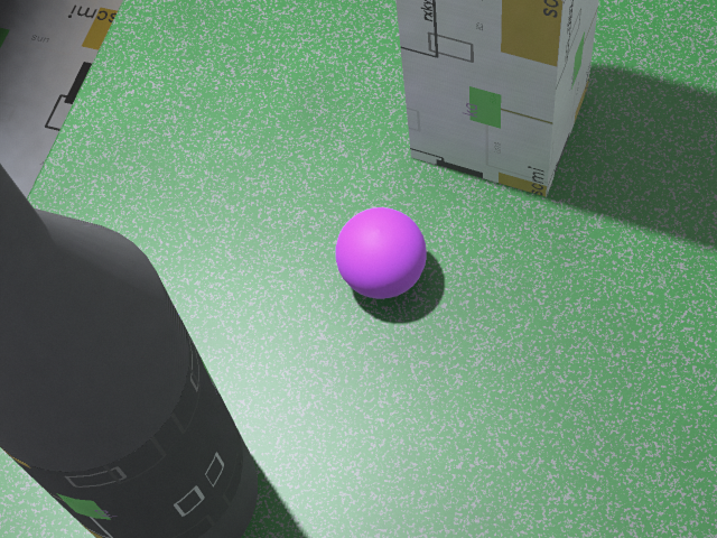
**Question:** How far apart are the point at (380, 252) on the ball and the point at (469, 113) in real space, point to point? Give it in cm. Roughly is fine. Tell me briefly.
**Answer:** Roughly 8 cm.

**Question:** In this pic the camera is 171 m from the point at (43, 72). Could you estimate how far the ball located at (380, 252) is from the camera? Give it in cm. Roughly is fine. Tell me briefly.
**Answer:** Maybe 57 cm.

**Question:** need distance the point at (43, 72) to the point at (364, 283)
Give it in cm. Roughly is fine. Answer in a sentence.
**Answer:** It comes to 123 cm.

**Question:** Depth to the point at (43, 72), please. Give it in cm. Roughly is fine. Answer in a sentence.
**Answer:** Roughly 171 cm. The 171 m figure must have the wrong number or unit.

